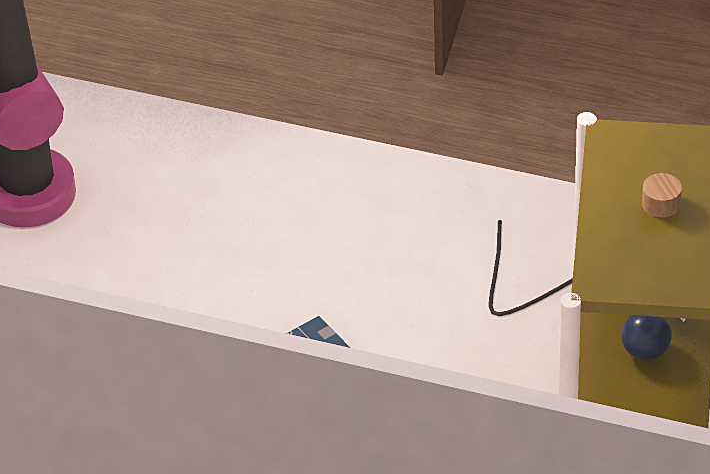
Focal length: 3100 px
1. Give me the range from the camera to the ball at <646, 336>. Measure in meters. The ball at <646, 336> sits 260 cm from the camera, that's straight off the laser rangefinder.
2.6
